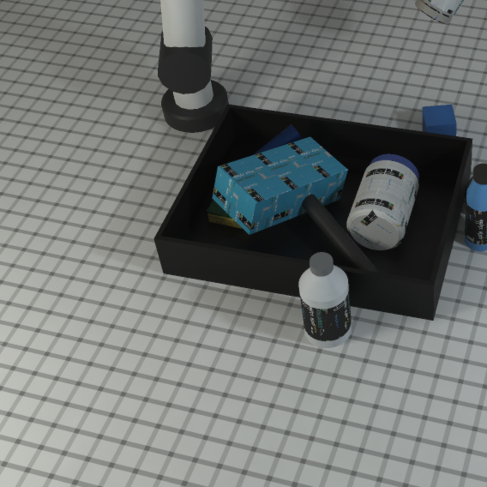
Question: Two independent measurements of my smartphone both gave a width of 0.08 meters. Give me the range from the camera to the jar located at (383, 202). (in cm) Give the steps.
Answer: Actual span ≈ 8.2 cm
Edge pixels: (357, 193), (410, 210)
Span in pixels = √((410 - 357)² + (210 - 193)²) = 56 px
Focal length ≈ 990 px
Depth = focal length × actual span / span in pixels = 990 × 8.2 / 56 = 145.0 cm
